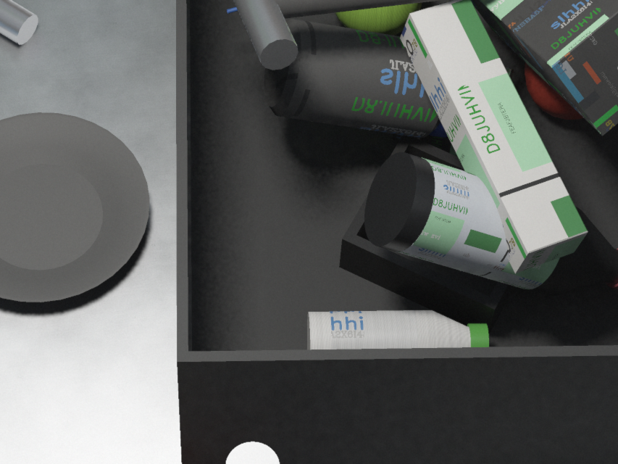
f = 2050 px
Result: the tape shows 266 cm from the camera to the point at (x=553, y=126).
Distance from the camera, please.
266 cm
